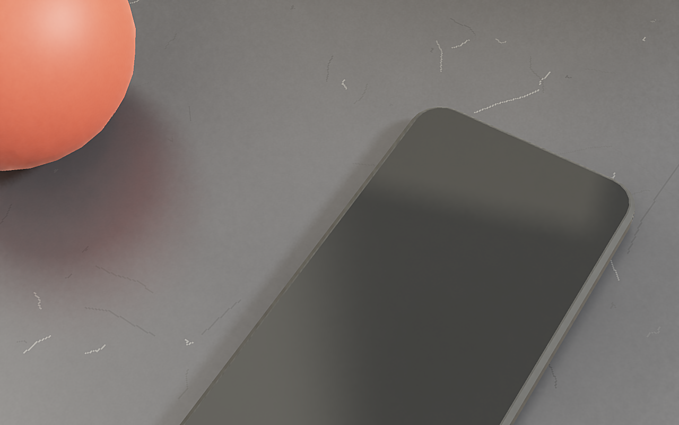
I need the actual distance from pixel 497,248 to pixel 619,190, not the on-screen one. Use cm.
Approx. 4 centimeters.
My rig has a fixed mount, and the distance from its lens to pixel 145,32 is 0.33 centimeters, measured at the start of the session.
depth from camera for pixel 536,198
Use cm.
Approx. 35 centimeters.
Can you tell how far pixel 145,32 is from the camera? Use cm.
I think there's been a mix-up: it looks like 40 centimeters, not 0.33 centimeters.
